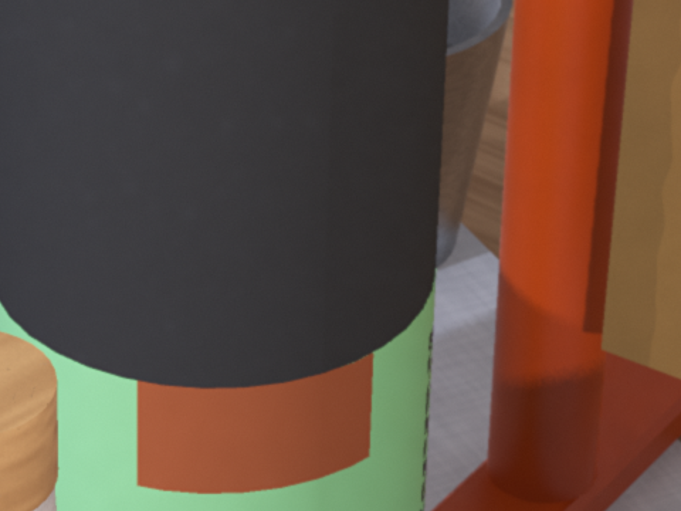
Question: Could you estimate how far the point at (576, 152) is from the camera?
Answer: Maybe 86.4 centimetres.

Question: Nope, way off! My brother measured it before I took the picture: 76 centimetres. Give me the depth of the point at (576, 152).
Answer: From what you told me, 76 centimetres.

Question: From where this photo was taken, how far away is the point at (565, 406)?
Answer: Depth: 79.4 centimetres.

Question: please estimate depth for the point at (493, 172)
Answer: That's 94.5 centimetres.

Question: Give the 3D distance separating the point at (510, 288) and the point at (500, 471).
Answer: 4.7 centimetres

